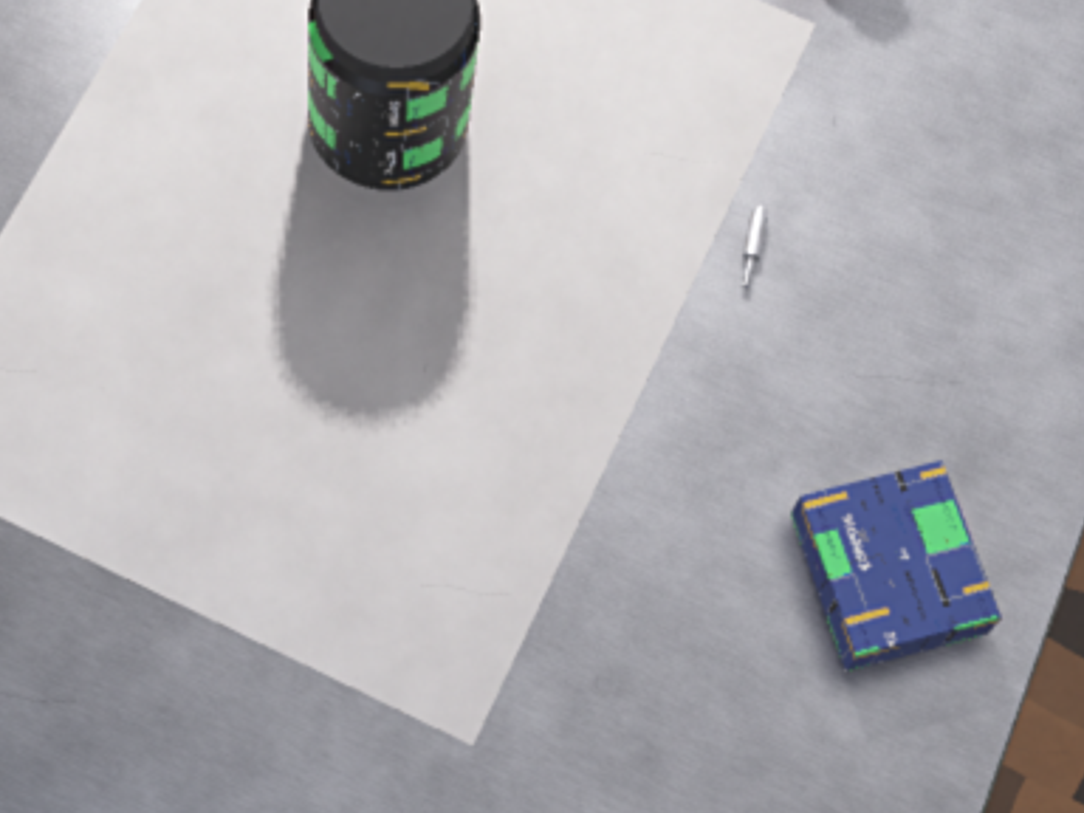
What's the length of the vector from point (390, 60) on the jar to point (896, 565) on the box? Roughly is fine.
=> 1 ft
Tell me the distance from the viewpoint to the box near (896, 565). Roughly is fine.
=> 4 ft
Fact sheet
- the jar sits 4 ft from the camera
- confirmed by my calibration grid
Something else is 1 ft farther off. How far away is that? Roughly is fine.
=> 5 ft
